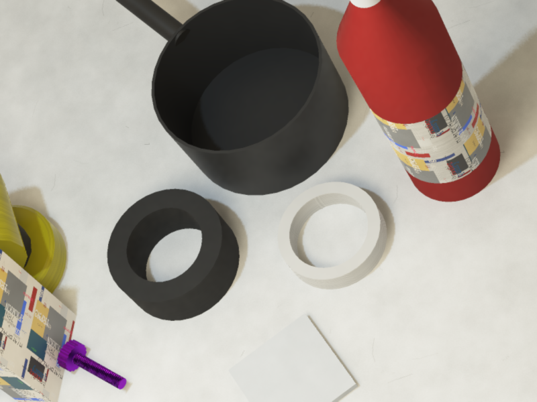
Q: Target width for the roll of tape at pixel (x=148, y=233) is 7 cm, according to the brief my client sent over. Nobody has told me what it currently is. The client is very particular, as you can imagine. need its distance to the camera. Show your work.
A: True size ~ 12.5 cm
Opposite edges: (128, 209), (219, 300)
Apparent size = sqrt((219 - 128)**2 + (300 - 209)**2) = 129 px
Focal length ~ 1680 px
Depth = focal length * true size / apparent size = 1680 * 12.5 / 129 = 162.8 cm
